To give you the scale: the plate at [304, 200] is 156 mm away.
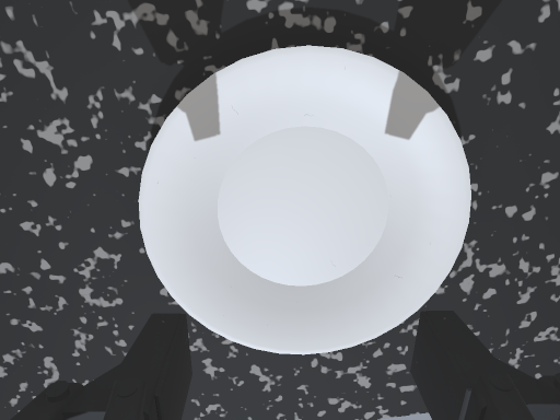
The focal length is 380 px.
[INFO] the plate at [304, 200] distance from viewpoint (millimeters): 156
